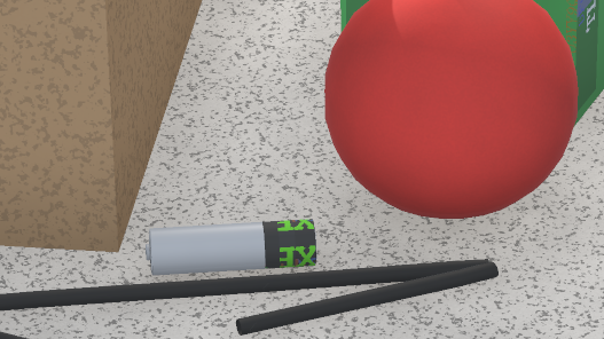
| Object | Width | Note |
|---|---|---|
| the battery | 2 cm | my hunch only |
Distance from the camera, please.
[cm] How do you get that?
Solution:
Physical span ≈ 1.4 cm
Endpoints: (229, 223), (232, 269)
Apparent span = sqrt((232 - 229)^2 + (269 - 223)^2) = 46 px
Focal length ≈ 3570 px
Depth = focal length * physical span / apparent span = 3570 * 1.4 / 46 = 108.7 cm
